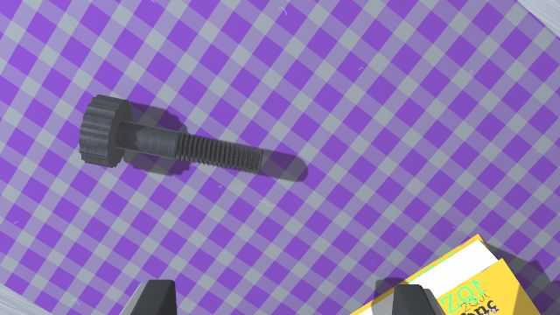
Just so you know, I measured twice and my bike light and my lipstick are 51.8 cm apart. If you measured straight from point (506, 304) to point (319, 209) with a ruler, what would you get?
Around 9 cm, point to point.

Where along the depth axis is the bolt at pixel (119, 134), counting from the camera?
Looks like 18.1 cm.

